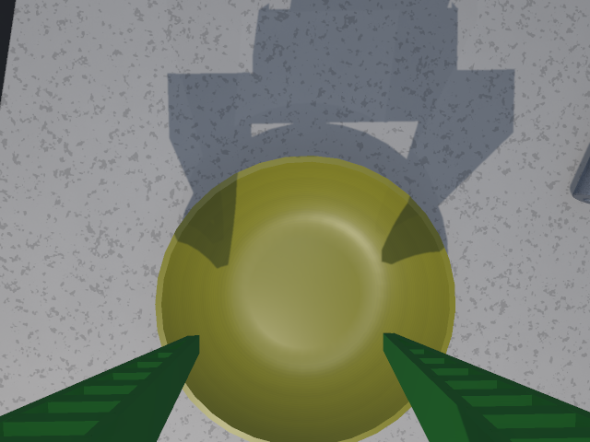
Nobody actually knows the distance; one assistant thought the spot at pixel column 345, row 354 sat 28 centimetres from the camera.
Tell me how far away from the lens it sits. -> about 21 centimetres
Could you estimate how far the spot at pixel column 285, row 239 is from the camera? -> about 20 centimetres
